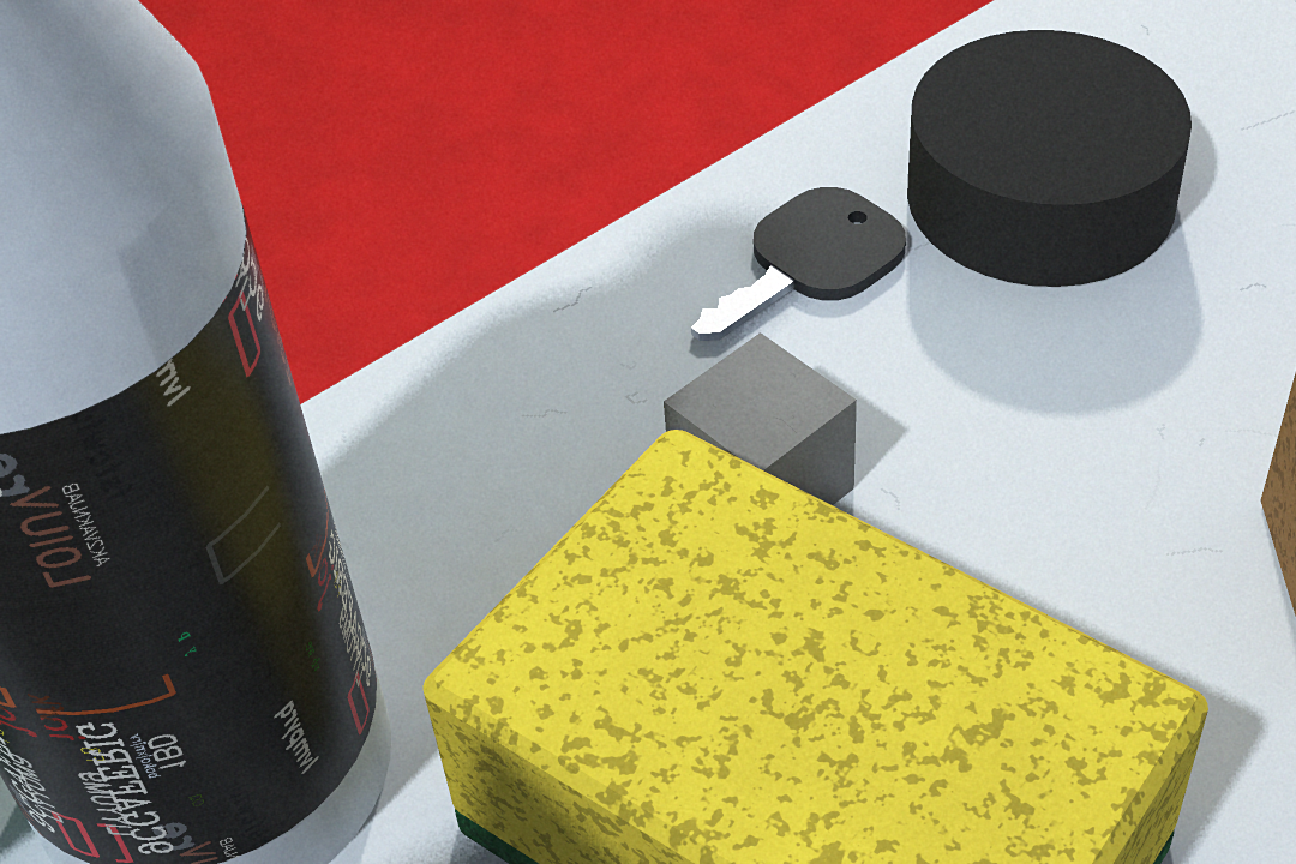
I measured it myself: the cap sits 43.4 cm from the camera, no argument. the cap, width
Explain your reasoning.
Depth ≈ 43.4 cm (given)
Opposite edges: (910, 143), (1182, 173)
Span in the image = √((1182 - 910)² + (173 - 143)²) = 274 px
Focal length ≈ 1900 px
Actual span = depth × span in the image / focal length = 43.4 × 274 / 1900 = 6.3 cm
